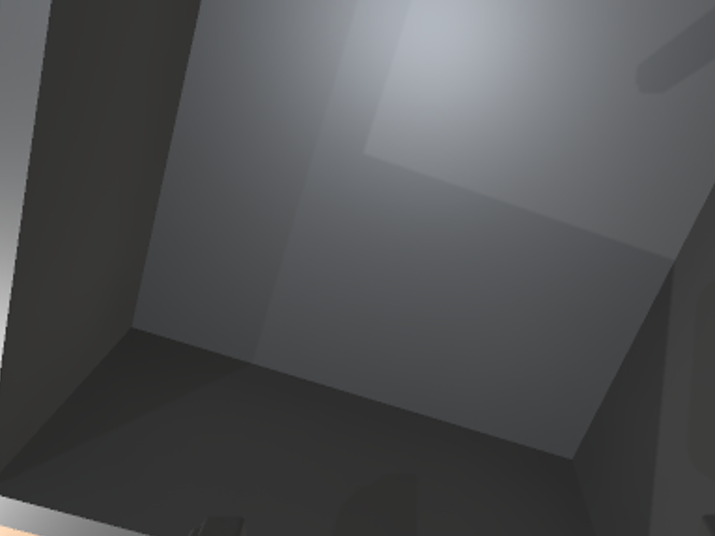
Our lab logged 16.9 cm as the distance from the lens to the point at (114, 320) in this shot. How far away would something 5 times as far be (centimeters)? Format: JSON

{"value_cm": 84.5}

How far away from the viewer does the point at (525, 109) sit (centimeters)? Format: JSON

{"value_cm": 15.6}

